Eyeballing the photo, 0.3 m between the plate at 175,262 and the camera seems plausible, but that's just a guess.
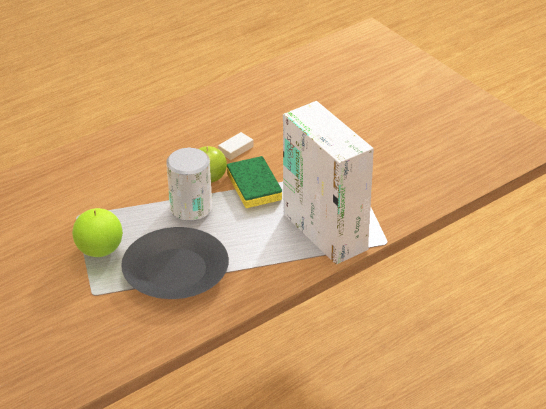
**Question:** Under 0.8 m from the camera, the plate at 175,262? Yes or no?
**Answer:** no

